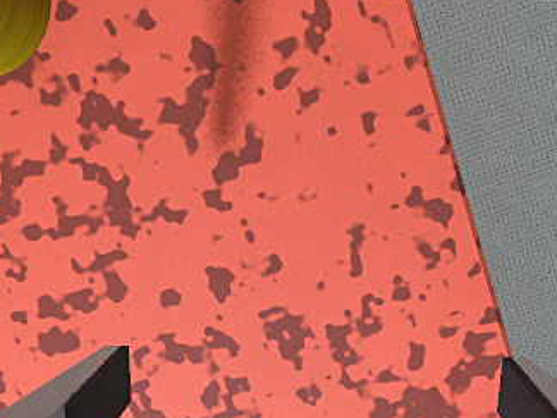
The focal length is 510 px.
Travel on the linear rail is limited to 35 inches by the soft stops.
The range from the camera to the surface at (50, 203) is 7 inches.
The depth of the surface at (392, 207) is 6 inches.
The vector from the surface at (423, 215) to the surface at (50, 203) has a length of 5 inches.
